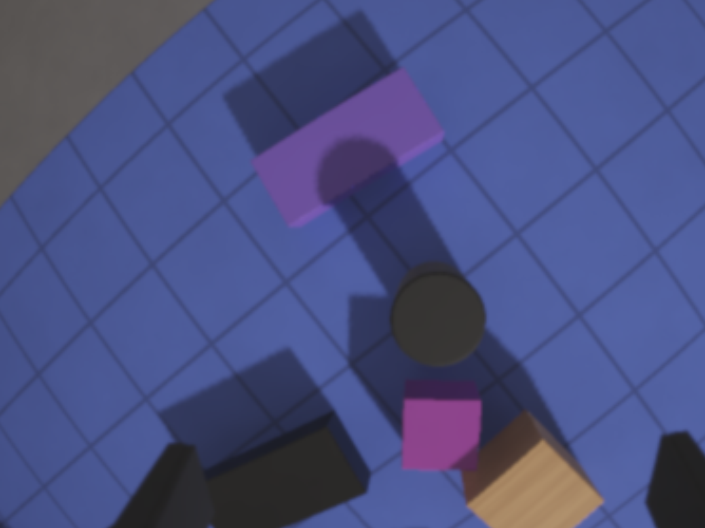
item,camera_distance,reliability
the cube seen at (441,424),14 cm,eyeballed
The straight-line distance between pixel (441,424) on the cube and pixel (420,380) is 3.8 cm.
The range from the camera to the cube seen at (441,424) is 27.7 cm.
